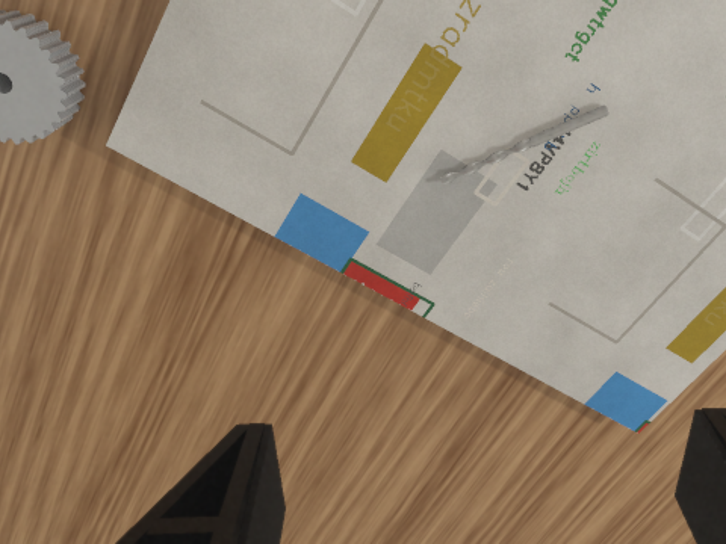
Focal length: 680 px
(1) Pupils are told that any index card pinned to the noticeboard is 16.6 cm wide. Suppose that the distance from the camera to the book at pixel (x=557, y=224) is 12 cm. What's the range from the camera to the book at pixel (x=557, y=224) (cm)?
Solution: 12
